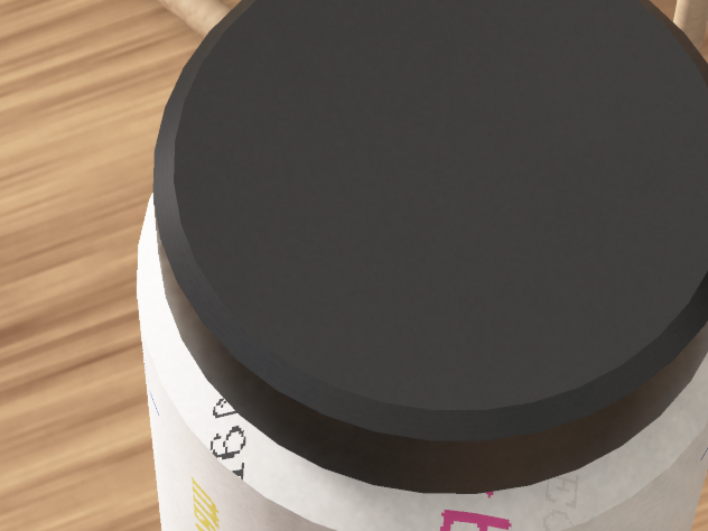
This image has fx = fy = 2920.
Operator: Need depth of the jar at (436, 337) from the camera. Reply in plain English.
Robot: I'd estimate 26cm.
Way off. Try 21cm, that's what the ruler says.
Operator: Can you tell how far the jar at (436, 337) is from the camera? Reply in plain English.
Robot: It's 21cm away.
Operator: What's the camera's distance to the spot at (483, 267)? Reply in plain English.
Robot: 21cm.
